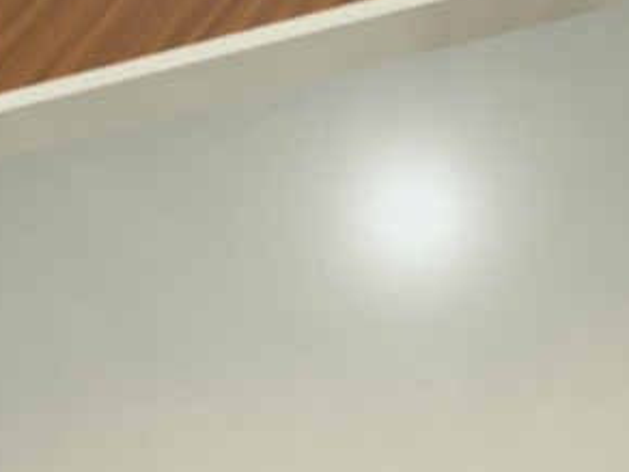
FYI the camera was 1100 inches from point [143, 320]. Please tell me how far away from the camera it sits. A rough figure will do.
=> Roughly 10 inches. The 1100 inches figure must have the wrong number or unit.
